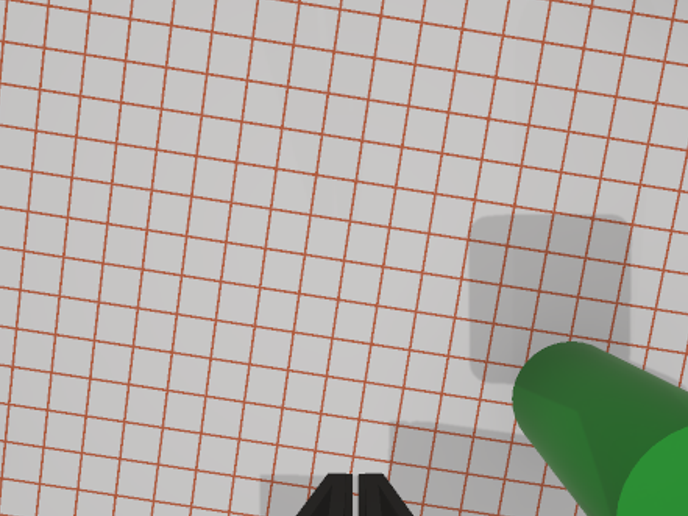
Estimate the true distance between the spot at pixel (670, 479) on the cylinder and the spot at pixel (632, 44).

about 107 mm

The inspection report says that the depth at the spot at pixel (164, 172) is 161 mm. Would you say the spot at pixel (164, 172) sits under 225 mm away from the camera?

yep

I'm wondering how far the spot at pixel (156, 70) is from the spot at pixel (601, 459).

about 133 mm

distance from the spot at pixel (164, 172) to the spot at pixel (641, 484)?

about 127 mm

